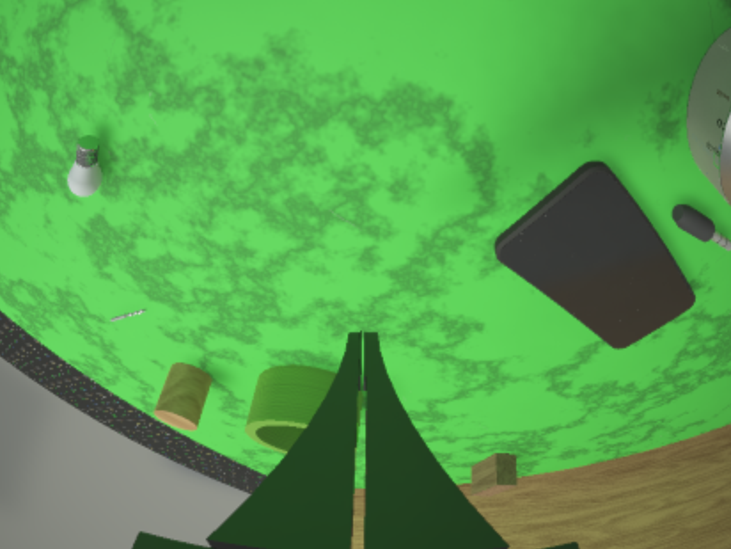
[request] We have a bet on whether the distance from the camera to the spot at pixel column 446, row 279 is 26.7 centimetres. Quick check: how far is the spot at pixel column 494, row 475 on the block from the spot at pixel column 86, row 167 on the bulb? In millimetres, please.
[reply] Estimated: 484 mm.
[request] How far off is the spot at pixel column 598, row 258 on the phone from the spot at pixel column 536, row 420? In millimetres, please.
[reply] About 231 mm.
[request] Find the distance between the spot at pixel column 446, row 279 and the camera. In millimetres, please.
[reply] About 205 mm from the camera.
